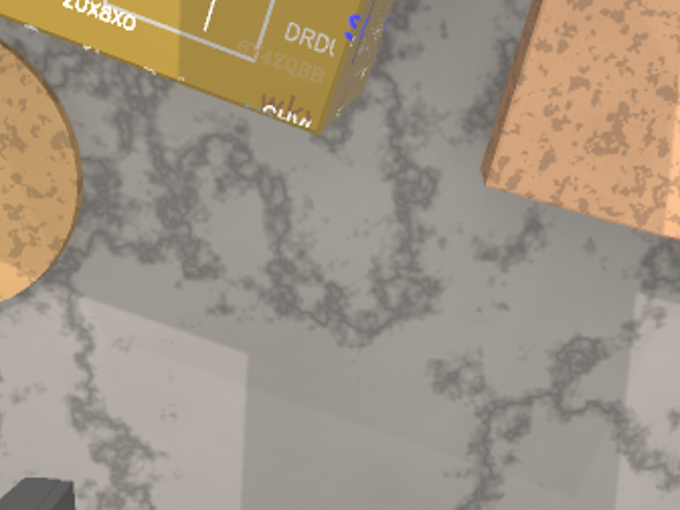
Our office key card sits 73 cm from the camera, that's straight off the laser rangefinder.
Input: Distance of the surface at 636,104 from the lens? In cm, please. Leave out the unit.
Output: 18.9
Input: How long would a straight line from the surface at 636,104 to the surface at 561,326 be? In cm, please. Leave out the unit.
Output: 7.6
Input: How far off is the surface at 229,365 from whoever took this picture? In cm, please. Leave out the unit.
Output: 25.2
